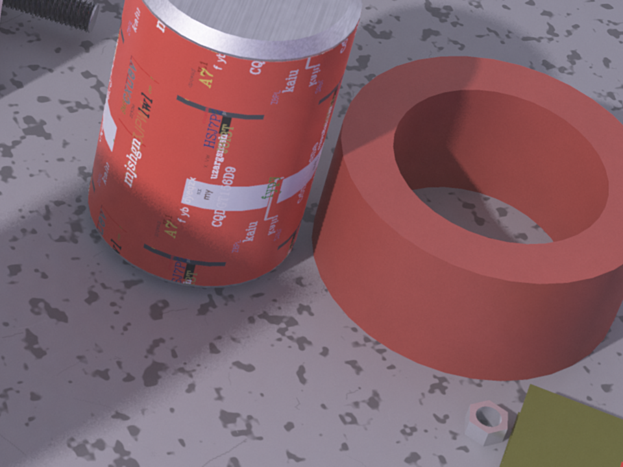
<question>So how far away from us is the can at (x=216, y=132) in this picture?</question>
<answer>roughly 69.5cm</answer>
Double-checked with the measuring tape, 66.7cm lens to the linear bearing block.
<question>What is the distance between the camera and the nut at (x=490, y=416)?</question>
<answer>roughly 73.1cm</answer>
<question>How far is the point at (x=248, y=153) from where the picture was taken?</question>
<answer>roughly 70.2cm</answer>
